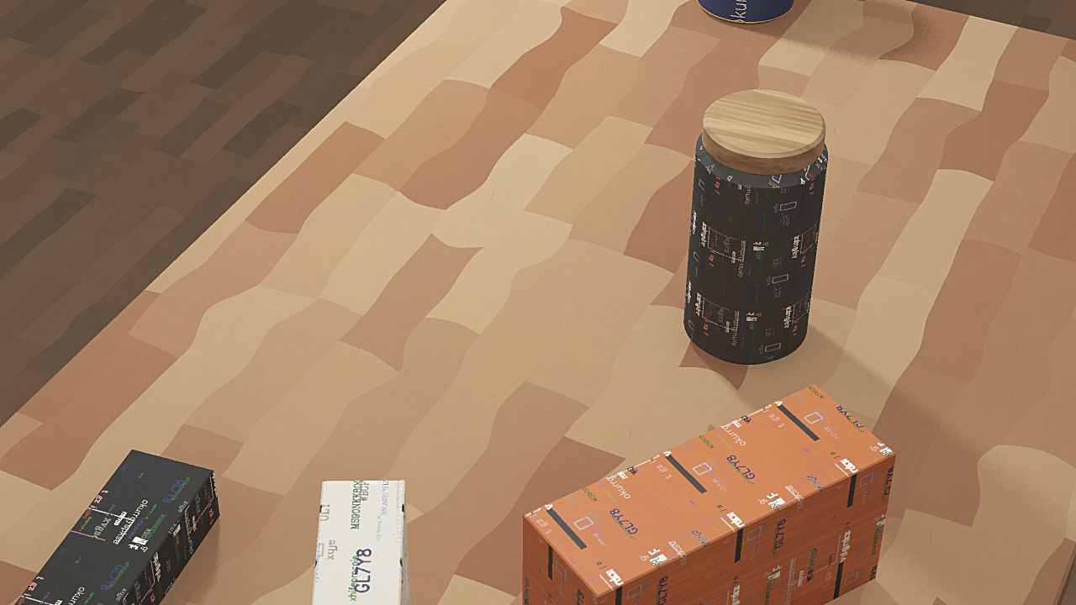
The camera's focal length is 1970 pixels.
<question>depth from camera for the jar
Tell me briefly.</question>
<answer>1.098 meters or so.</answer>
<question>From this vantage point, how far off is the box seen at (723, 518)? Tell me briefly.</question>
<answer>Depth: 0.941 meters.</answer>
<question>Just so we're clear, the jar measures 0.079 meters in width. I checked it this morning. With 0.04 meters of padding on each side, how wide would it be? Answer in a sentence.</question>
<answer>That comes to 0.159 meters.</answer>
